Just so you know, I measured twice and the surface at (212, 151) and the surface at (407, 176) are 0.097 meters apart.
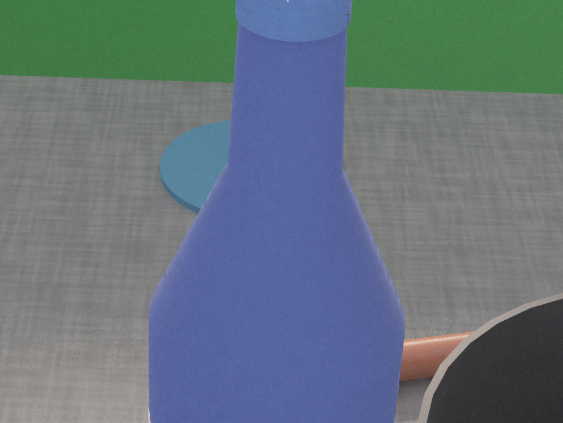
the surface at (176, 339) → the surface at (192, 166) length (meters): 0.371
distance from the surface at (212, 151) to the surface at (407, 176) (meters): 0.097
